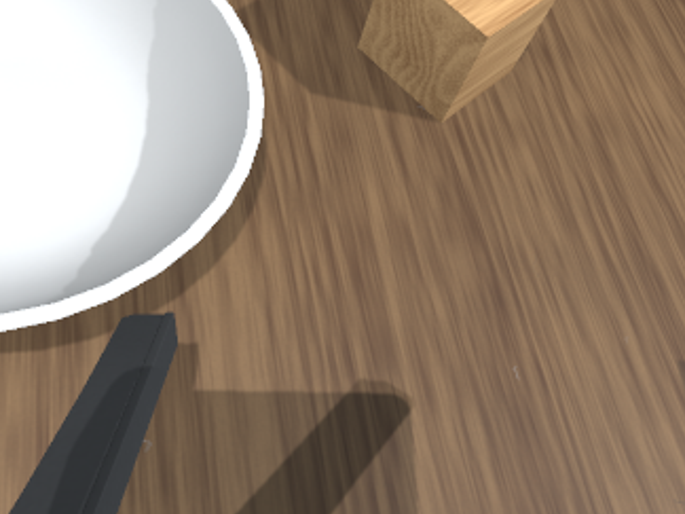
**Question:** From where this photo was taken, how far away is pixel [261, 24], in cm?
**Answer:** Close to 18.7 centimetres.

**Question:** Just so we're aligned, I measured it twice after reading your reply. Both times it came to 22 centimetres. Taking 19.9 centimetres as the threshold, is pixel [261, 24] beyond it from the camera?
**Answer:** Yes.

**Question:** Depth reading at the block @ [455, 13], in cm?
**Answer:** The depth is 18.8 centimetres.

